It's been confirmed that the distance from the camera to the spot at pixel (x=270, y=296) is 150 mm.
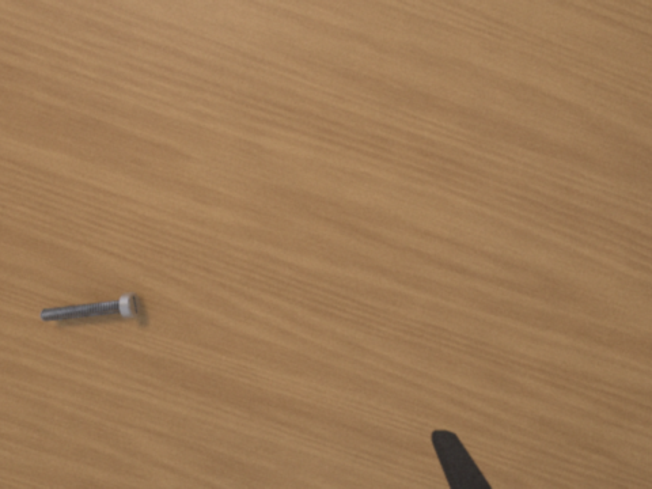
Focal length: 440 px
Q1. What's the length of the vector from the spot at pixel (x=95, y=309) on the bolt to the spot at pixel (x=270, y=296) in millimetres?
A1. The Euclidean distance from the spot at pixel (x=95, y=309) on the bolt to the spot at pixel (x=270, y=296) measures 57 mm.

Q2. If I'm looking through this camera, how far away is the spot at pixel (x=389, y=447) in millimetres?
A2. Relative to the camera, the spot at pixel (x=389, y=447) sits at a depth of 155 mm.

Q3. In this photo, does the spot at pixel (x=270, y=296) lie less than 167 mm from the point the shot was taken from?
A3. yes

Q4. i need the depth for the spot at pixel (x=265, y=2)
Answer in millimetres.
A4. The depth at the spot at pixel (x=265, y=2) is 139 mm.

